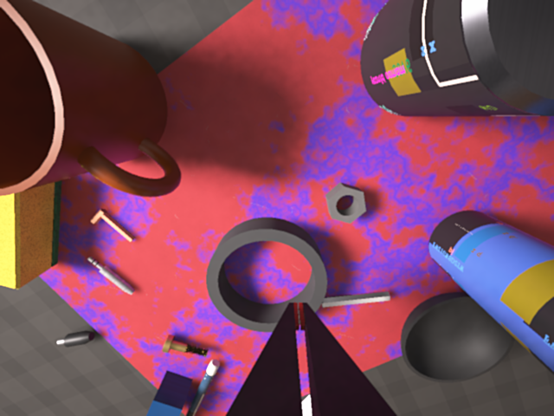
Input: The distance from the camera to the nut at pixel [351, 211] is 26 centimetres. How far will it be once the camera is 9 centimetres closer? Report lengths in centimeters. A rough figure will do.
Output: 17 centimetres.
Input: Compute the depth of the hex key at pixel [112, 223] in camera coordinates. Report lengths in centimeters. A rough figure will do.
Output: 27 centimetres.
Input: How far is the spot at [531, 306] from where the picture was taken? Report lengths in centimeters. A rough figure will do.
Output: 16 centimetres.
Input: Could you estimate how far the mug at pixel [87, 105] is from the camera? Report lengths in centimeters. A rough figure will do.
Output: 14 centimetres.
